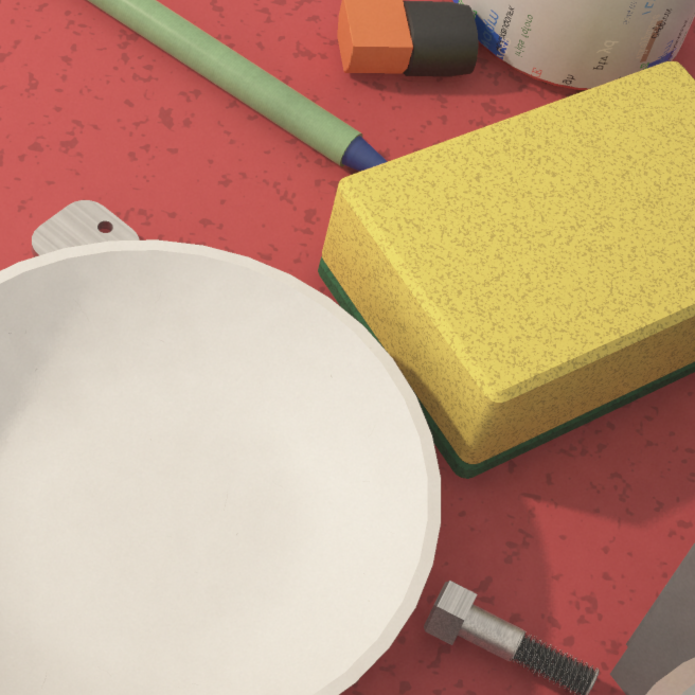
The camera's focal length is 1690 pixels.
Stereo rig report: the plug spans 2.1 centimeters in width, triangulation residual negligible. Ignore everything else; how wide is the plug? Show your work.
Physical size ≈ 2.1 cm (as stated)
There's nothing to calculate: the width is 2.1 cm.
